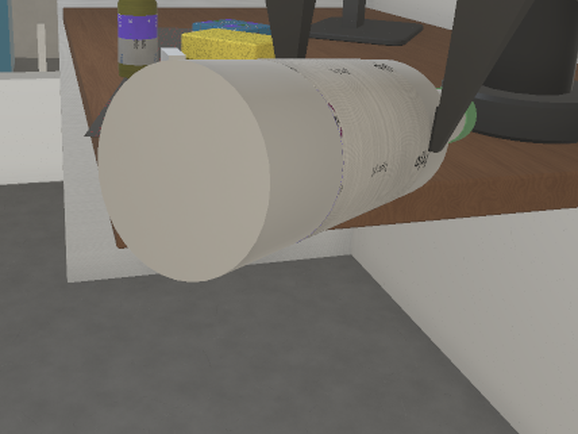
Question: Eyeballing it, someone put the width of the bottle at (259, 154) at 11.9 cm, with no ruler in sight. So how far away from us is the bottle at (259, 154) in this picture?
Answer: Roughly 16.6 cm

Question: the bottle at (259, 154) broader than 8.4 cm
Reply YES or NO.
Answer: NO

